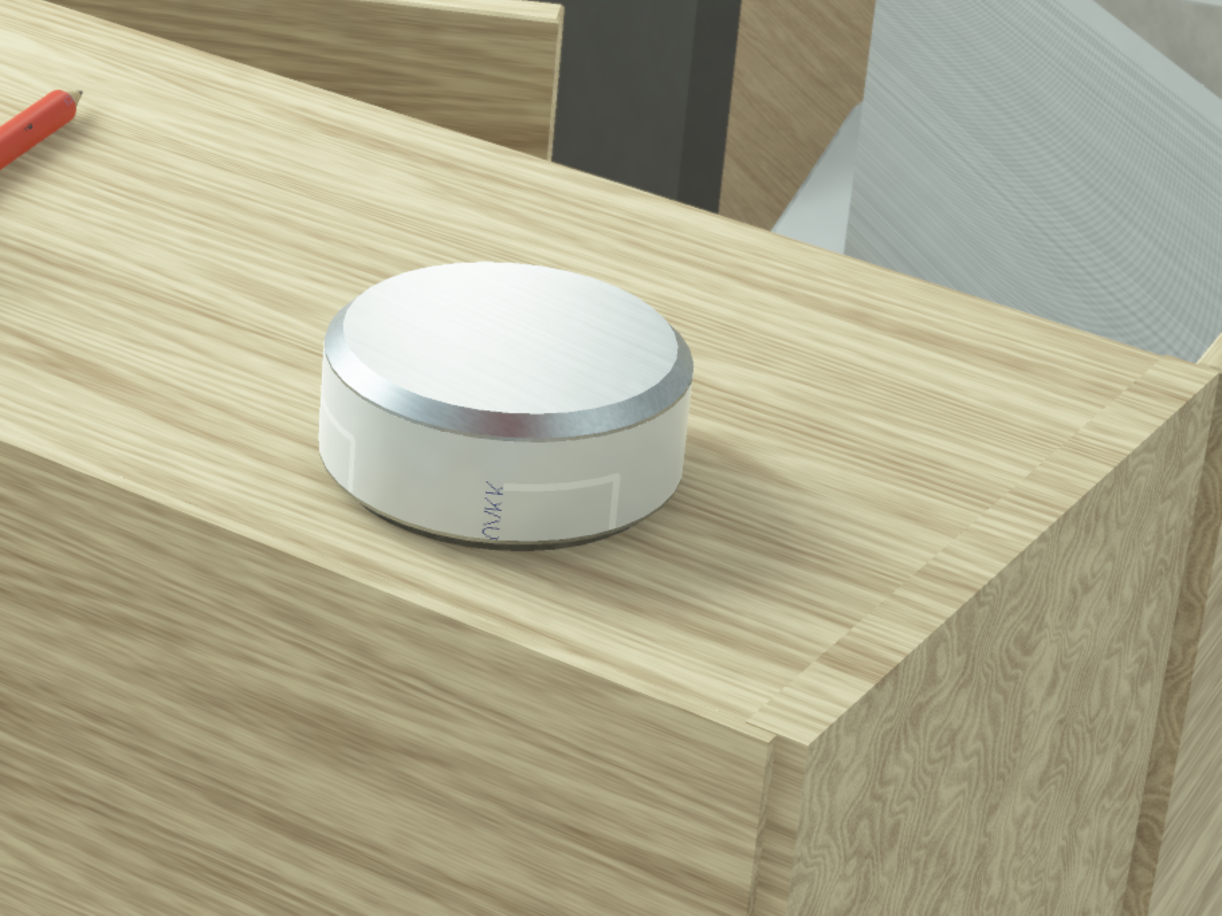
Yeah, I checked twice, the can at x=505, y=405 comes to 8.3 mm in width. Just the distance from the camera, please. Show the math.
8.3 mm can't be right, so I'll go by the picture.
Physical size ≈ 8.3 cm
Opposite edges: (321, 387), (686, 426)
Size in pixels = √((686 − 321)² + (426 − 387)²) = 367 px
Focal length ≈ 3670 px
Distance from the camera = focal length × physical size / size in pixels = 3670 × 8.3 / 367 = 83.0 cm
